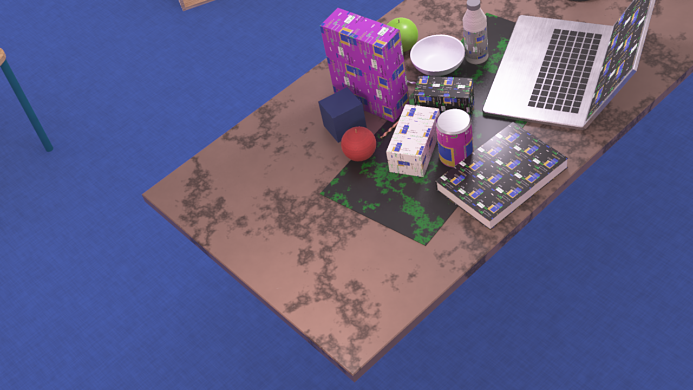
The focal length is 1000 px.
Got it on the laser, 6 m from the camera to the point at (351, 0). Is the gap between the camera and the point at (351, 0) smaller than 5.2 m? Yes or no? no
